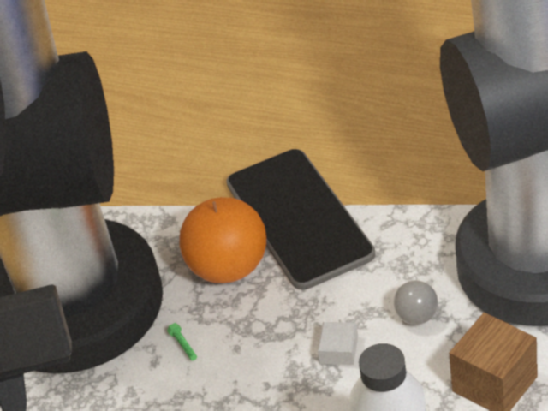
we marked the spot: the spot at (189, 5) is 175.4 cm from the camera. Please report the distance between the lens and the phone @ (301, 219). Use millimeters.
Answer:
approx. 1450 millimetres
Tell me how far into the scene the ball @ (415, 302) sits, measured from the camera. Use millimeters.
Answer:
approx. 1317 millimetres
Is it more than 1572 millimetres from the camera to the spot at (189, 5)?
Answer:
yep
